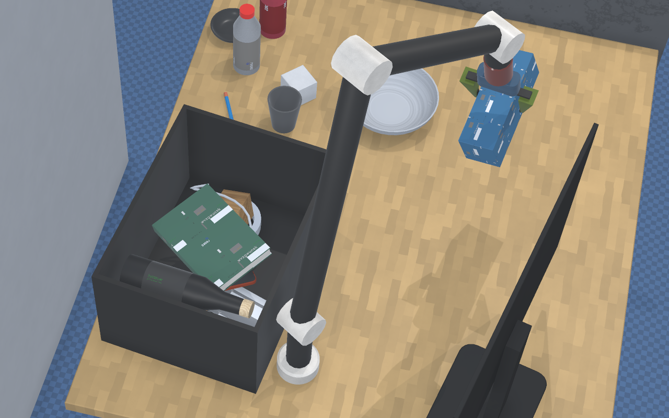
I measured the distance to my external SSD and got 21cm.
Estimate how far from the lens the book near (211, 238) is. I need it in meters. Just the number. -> 2.55
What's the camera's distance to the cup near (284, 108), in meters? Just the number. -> 2.92
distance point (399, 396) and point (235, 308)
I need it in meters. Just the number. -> 0.36
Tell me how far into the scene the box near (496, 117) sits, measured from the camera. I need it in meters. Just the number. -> 2.48
